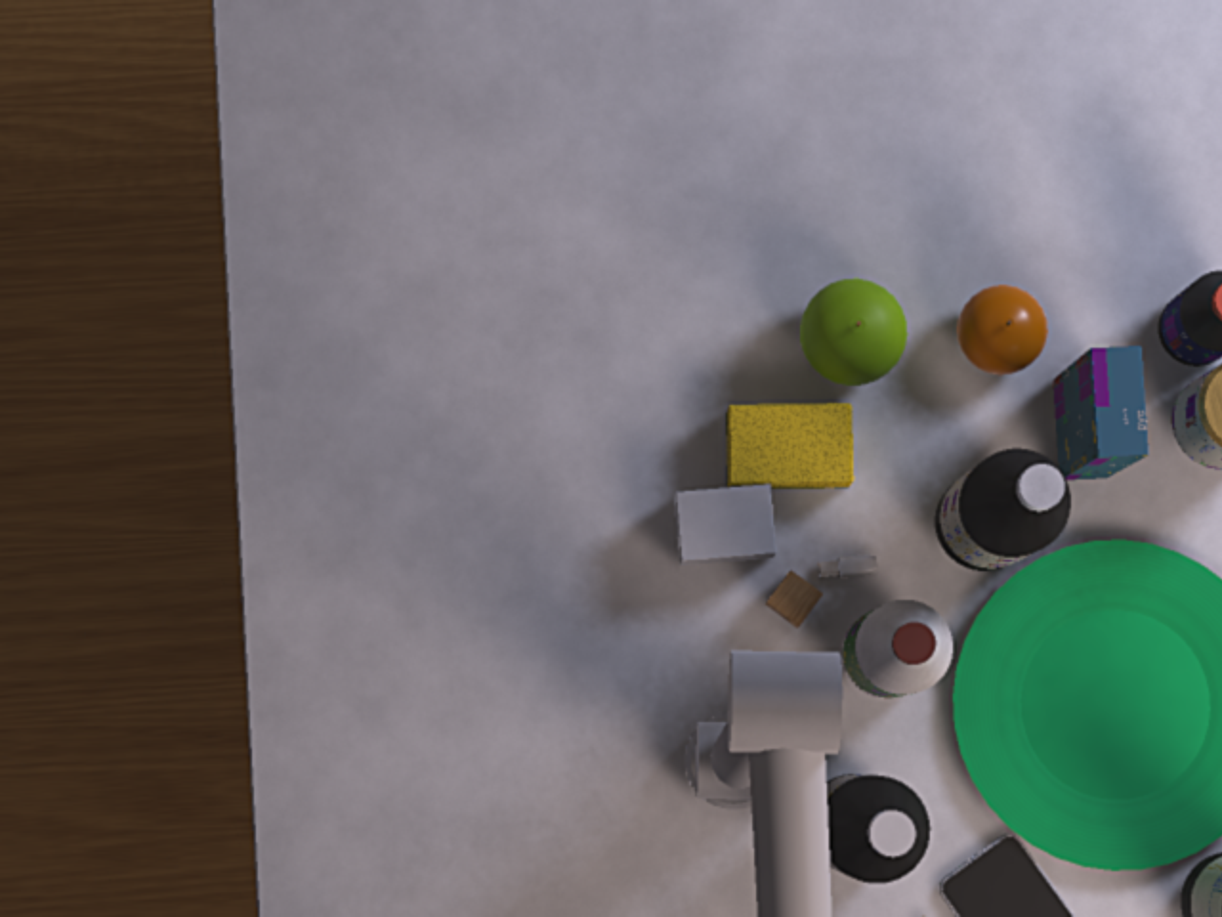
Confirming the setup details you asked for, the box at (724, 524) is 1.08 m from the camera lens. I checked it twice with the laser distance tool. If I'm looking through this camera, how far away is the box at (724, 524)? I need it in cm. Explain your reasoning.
Distance ~ 108.0 cm (as stated)
No estimate is needed, so the answer is 108.0 cm.
